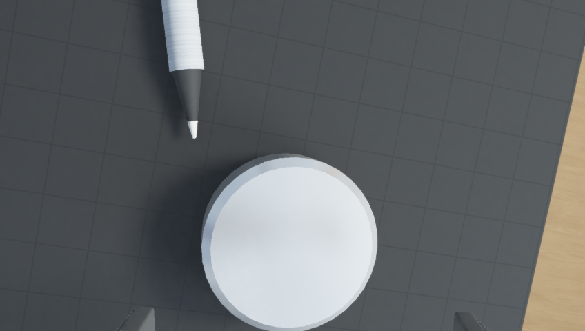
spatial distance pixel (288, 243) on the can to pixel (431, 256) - 9.7 cm
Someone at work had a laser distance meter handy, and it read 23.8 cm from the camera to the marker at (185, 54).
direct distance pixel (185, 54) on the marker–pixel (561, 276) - 107.7 cm
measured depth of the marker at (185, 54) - 23.8 cm
